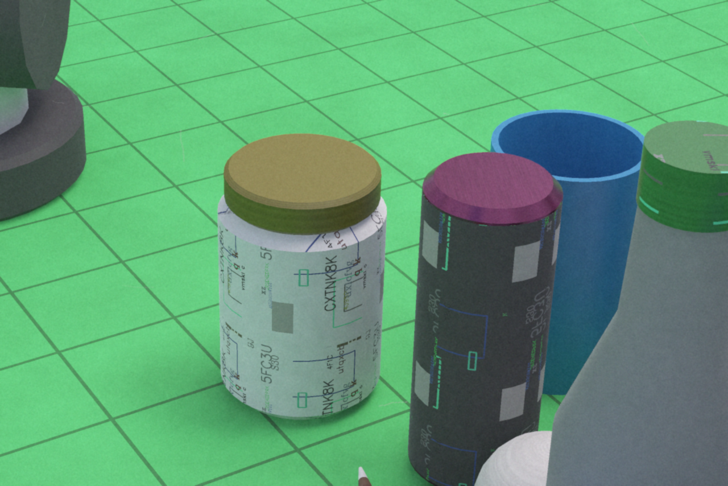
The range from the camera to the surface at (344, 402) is 68 centimeters.
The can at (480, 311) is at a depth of 59 centimeters.
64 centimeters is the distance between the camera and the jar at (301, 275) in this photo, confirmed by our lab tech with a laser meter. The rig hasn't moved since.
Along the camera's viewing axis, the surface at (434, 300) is 60 centimeters out.
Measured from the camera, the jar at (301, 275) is 64 centimeters away.
